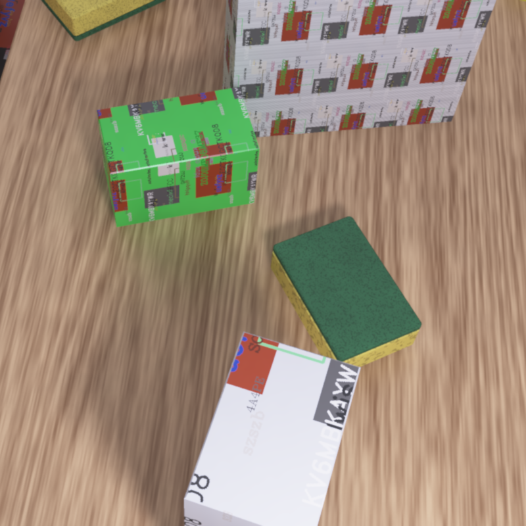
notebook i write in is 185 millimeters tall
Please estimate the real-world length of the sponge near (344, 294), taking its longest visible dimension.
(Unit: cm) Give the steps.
Depth ≈ 69.1 cm
Endpoints: (309, 231), (382, 357)
Size in pixels = √((382 - 309)² + (357 - 231)²) = 146 px
Focal length ≈ 920 px
True size = depth · size in pixels / focal length = 69.1 · 146 / 920 = 11.0 cm
